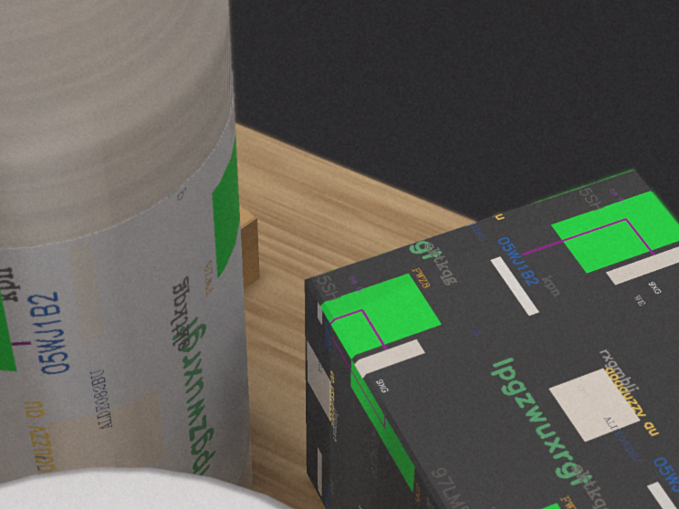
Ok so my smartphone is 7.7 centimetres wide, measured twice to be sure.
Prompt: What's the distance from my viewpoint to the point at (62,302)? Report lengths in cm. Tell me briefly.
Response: About 26 centimetres.

